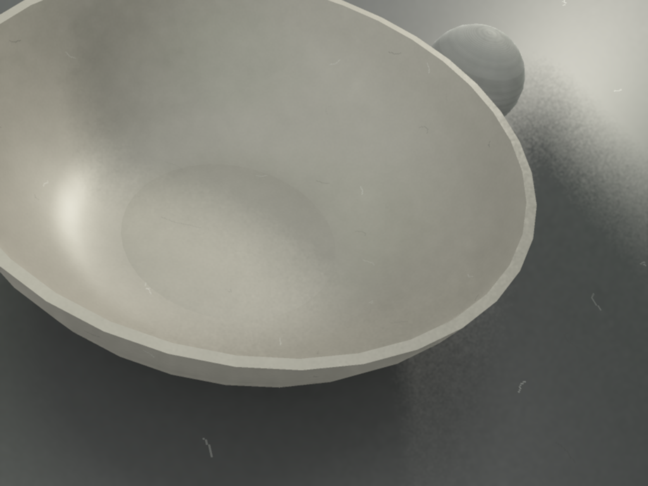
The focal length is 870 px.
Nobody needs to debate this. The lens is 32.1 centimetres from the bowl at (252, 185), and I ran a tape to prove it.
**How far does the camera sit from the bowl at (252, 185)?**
32.1 centimetres.

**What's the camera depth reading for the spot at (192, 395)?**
Around 25.8 centimetres.

